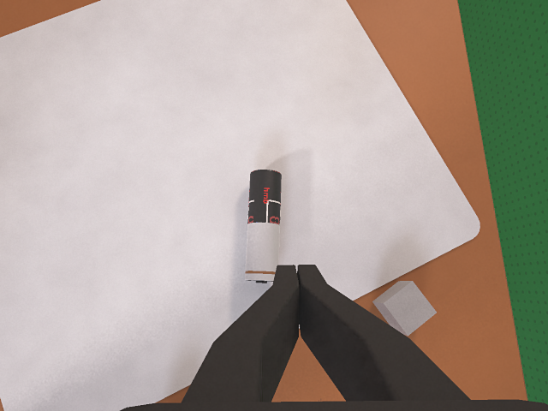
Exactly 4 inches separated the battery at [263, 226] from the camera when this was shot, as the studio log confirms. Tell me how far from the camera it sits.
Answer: 4 inches.
